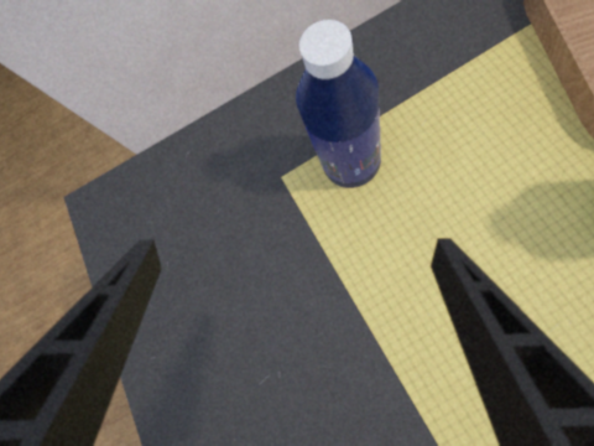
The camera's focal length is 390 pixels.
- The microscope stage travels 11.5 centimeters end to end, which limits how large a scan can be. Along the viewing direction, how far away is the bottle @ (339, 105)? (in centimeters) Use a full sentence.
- The camera is separated from the bottle @ (339, 105) by 24.9 centimeters.
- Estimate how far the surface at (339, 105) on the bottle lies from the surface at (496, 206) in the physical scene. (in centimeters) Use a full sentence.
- The segment joining the surface at (339, 105) on the bottle and the surface at (496, 206) has a length of 18.8 centimeters.
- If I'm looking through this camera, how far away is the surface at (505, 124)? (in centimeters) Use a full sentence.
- Measured from the camera, the surface at (505, 124) is 35.8 centimeters away.
